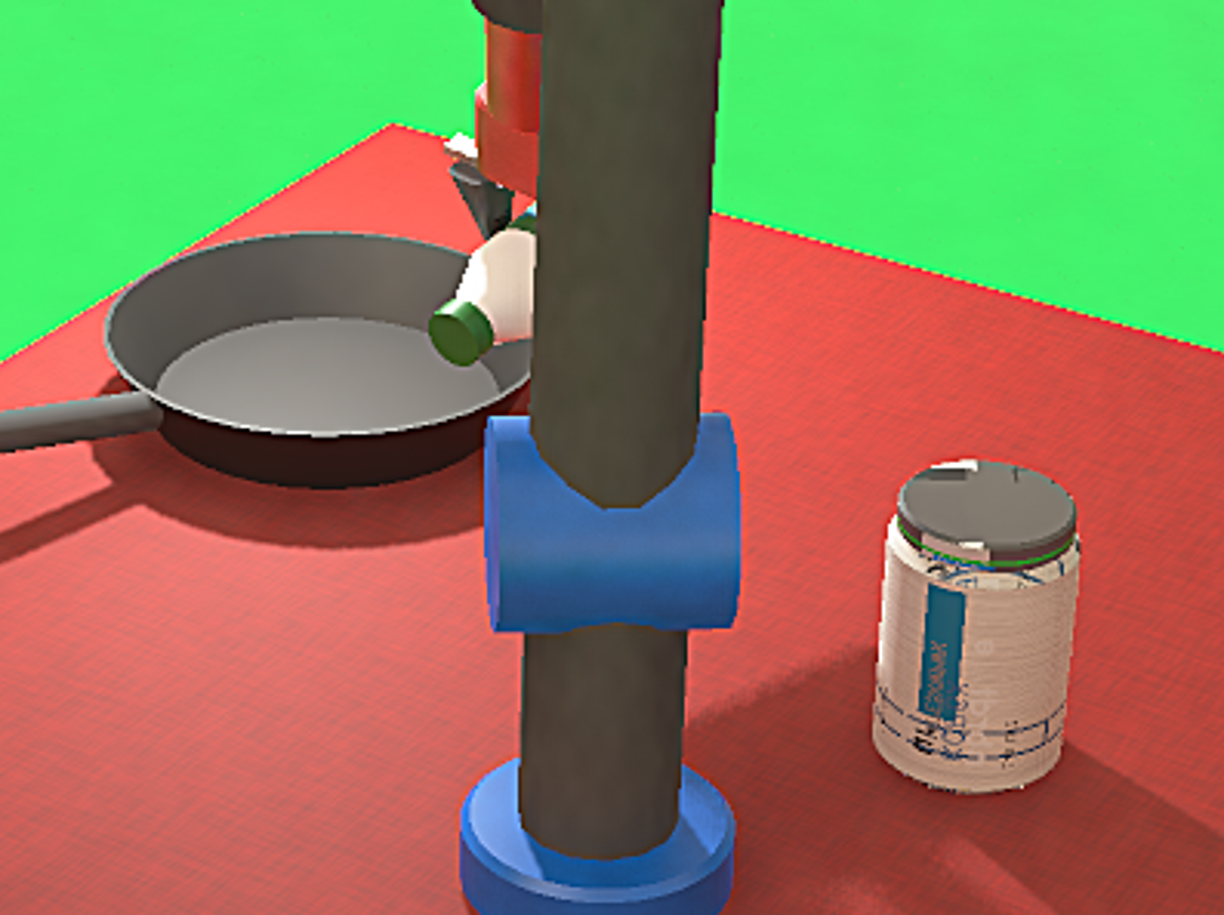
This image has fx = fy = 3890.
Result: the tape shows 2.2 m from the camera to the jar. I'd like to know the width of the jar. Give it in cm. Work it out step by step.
Distance: about 220.0 cm (your figure)
Edge pixels: (882, 618), (1070, 637)
Apparent size = sqrt((1070 - 882)^2 + (637 - 618)^2) = 189 px
Actual size = distance * apparent size / focal length = 220.0 * 189 / 3890 = 10.7 cm
